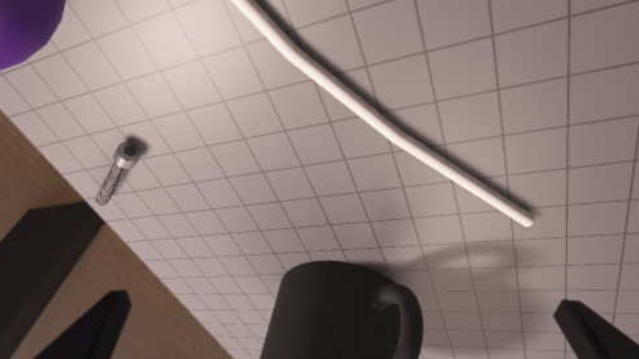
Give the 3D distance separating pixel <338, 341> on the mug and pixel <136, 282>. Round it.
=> 2.14 metres
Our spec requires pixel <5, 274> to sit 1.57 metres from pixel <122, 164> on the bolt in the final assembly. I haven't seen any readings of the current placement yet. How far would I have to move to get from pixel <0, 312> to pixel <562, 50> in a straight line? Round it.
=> 1.68 metres
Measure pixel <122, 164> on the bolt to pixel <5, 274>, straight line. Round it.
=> 1.68 metres
